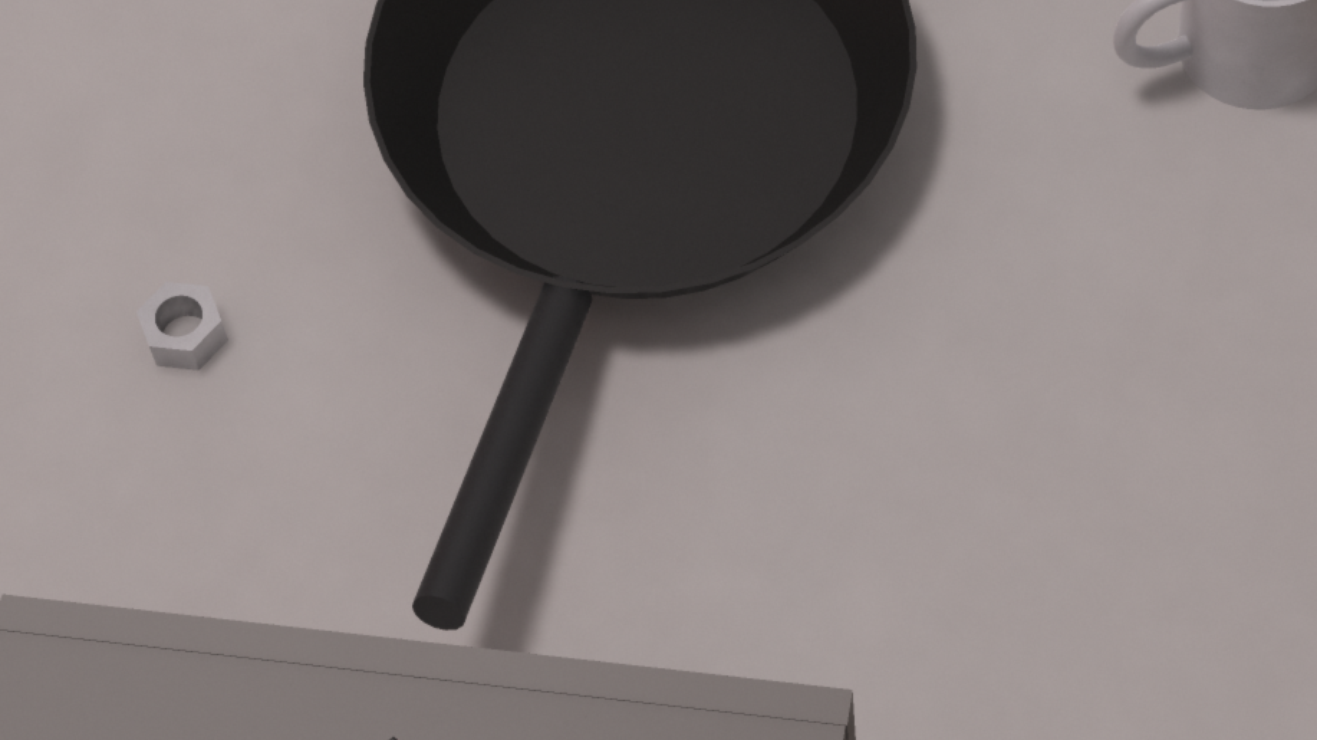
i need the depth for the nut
About 5.2 feet.
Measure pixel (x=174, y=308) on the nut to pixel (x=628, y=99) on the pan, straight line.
About 0.7 feet.
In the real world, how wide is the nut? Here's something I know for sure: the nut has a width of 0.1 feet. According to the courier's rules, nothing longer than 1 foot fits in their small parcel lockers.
0.1 feet
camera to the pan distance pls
It's 5.2 feet away.
